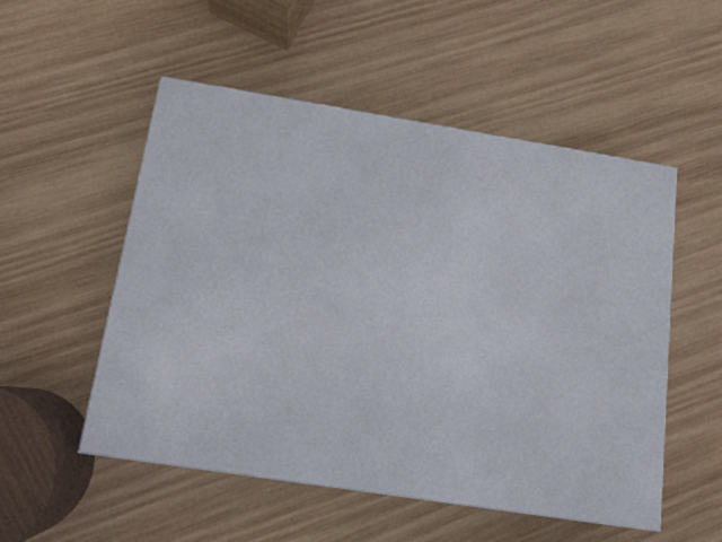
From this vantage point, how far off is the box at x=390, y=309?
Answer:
About 10 in.
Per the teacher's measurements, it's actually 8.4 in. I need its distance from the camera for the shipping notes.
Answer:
8.4 in.
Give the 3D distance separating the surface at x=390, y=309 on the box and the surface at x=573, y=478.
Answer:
About 3 in.
